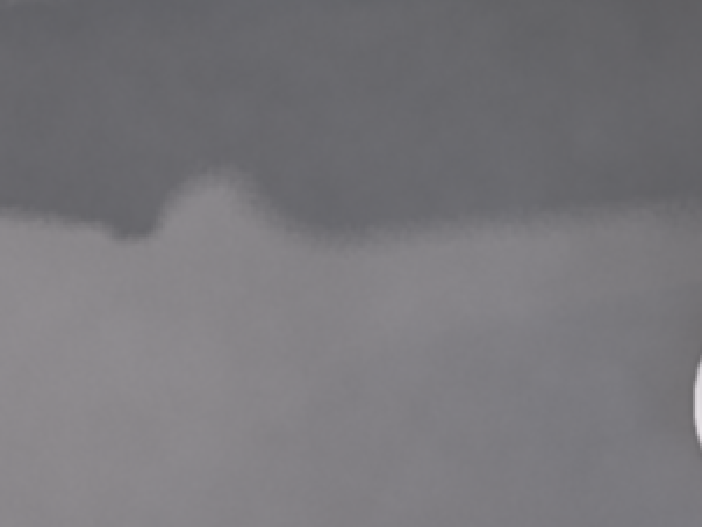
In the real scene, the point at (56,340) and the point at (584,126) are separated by 10 cm, point to point.
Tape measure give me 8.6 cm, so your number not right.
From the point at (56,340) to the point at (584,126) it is 8.6 cm.
